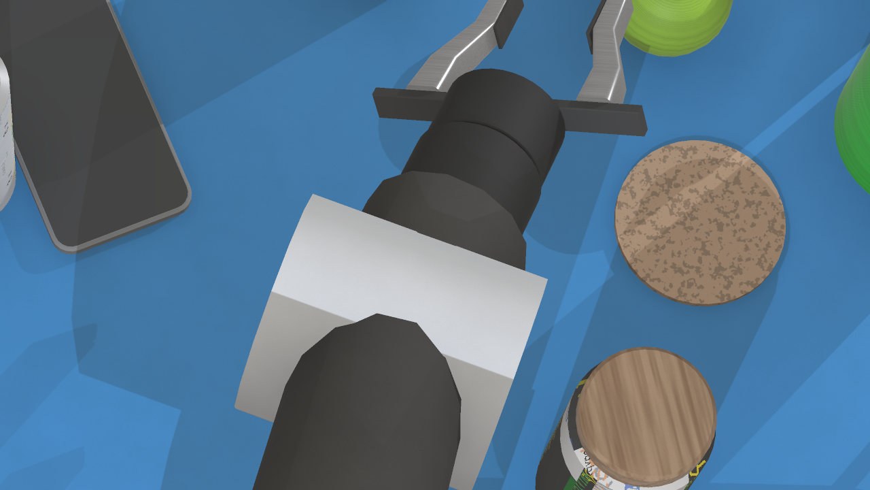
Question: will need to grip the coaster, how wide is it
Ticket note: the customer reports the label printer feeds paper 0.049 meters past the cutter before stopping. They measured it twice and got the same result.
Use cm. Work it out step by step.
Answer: Distance from the camera ≈ 169.7 cm
Opposite edges: (626, 179), (773, 267)
Size in the image = sqrt((773 - 626)^2 + (267 - 179)^2) = 171 px
Focal length ≈ 3360 px
Physical size = distance from the camera * size in the image / focal length = 169.7 * 171 / 3360 = 8.6 cm
